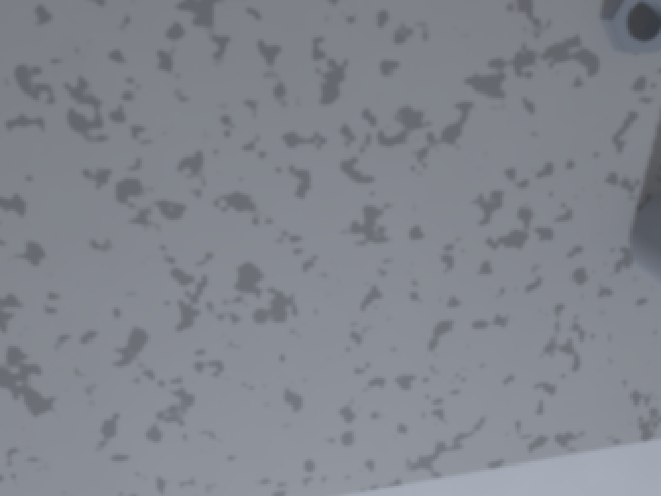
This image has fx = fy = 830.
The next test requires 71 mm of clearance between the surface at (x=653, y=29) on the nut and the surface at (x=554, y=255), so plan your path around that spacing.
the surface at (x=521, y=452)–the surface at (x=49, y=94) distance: 137 mm.
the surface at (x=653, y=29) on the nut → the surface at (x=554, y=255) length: 54 mm.
